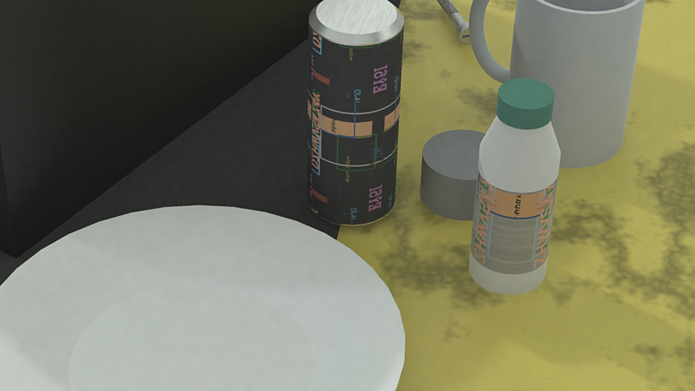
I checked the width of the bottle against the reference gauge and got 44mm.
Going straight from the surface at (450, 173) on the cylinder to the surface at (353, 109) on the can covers 86mm.
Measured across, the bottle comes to 44mm.
